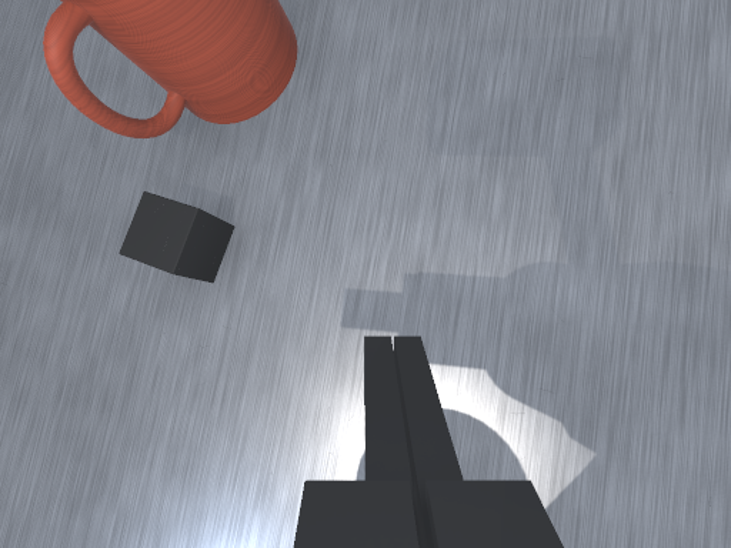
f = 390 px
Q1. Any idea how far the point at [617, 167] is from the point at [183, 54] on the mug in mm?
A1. 215

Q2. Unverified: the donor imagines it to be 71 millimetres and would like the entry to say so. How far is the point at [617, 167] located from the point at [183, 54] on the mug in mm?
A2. 215

